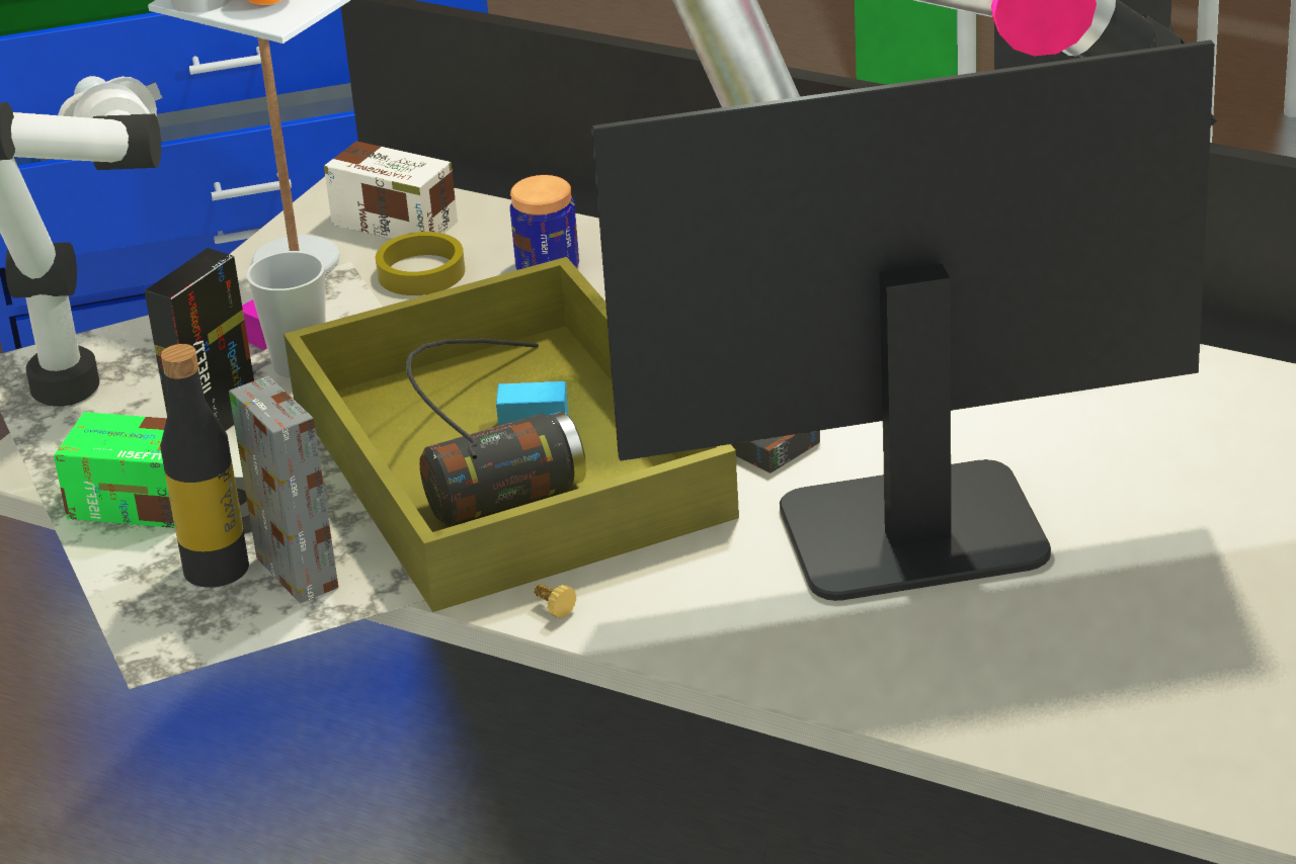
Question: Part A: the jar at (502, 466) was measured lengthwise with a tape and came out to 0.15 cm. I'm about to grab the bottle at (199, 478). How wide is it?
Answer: approx. 0.06 meters

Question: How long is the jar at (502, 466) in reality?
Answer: Roughly 0.15 meters. The 0.15 cm figure must have the wrong number or unit.

